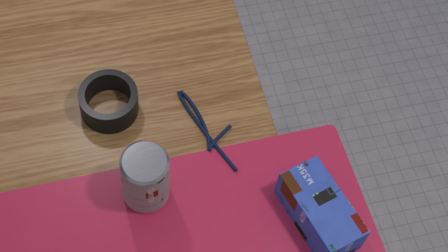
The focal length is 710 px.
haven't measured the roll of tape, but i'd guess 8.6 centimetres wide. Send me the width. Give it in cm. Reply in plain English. The span of the roll of tape from edge to edge is 9.6 centimetres.
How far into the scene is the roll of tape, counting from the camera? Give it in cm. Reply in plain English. The camera sees the roll of tape at a depth of 120.9 centimetres.
